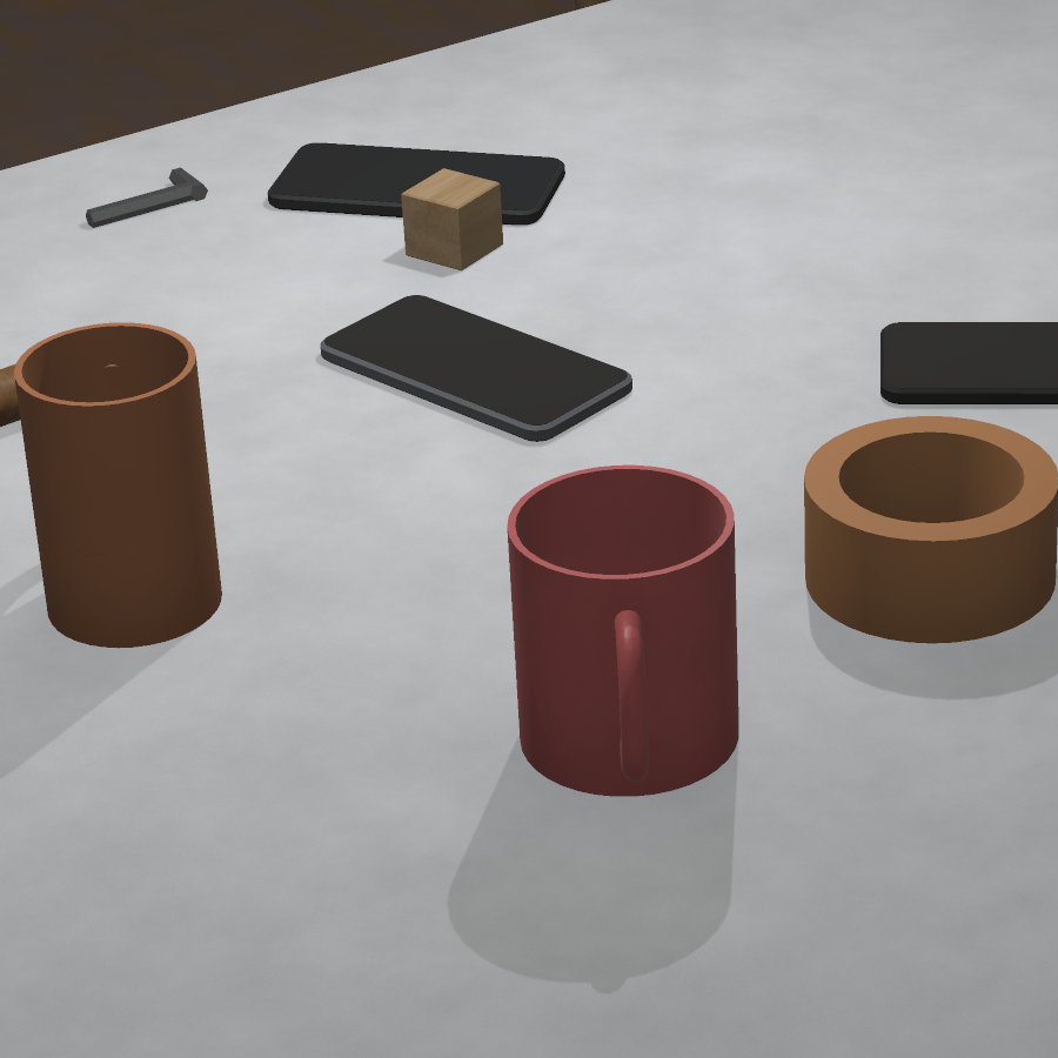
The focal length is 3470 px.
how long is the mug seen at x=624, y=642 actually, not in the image 0.13 m
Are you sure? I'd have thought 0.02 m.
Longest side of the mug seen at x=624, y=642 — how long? 0.13 m
